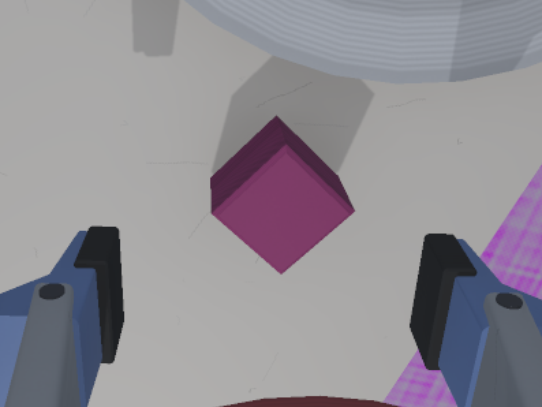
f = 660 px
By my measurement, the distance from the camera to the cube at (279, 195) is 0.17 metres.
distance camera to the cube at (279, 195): 0.17 metres
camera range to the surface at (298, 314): 0.219 metres
